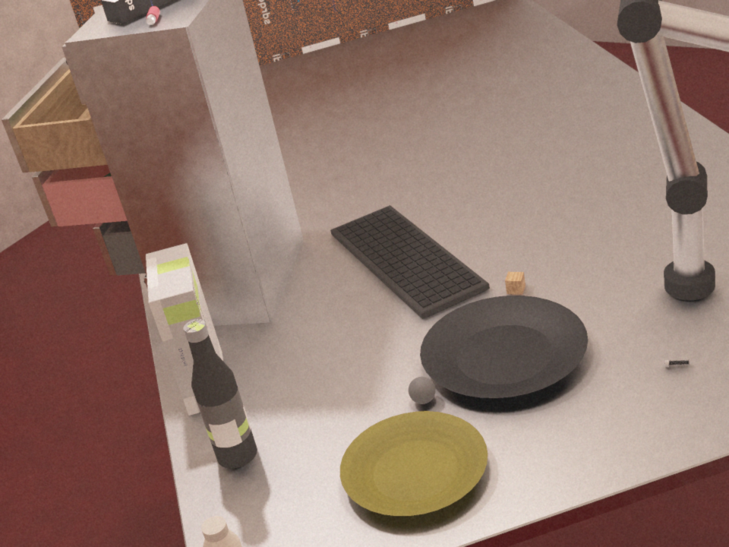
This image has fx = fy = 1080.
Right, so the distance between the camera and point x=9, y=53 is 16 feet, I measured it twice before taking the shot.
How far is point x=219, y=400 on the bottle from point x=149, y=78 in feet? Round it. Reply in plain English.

Measured point to point, point x=219, y=400 on the bottle and point x=149, y=78 are 2 feet apart.

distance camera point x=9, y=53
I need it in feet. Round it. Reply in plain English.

Point x=9, y=53 has a depth from the camera of 16 feet.

